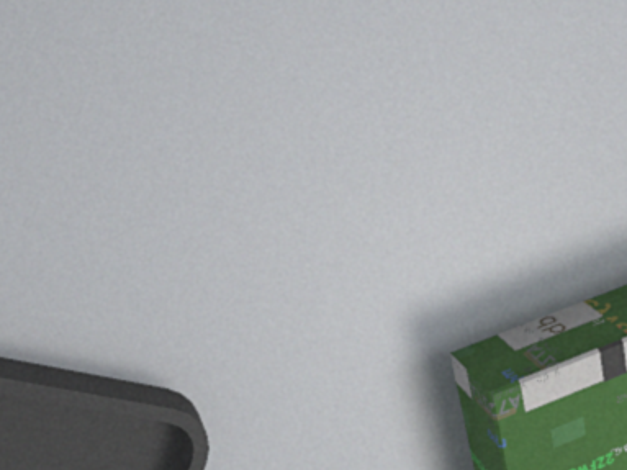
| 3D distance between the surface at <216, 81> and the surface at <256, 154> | 2 cm. |
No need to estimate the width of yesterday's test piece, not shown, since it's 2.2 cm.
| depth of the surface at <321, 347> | 25.1 cm. |
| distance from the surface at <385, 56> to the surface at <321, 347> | 7.5 cm. |
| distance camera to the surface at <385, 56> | 23 cm. |
